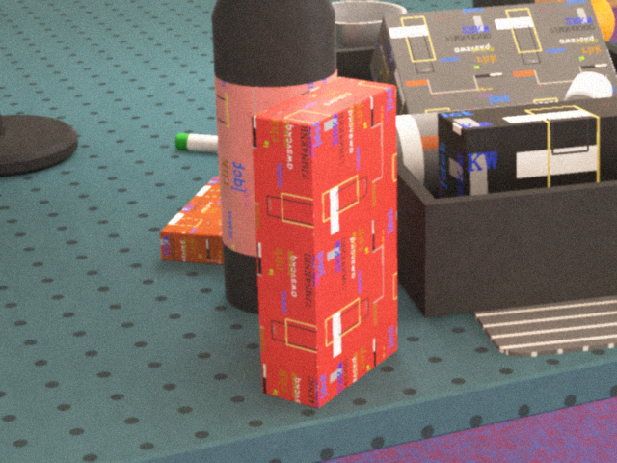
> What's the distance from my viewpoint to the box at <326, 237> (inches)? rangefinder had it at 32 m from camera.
32 m can't be right. It looks like about 32.2 inches.
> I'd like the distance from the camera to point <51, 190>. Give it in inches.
Roughly 47 inches.
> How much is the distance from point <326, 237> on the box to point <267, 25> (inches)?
Roughly 5.9 inches.
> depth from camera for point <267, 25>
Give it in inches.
Roughly 35.2 inches.
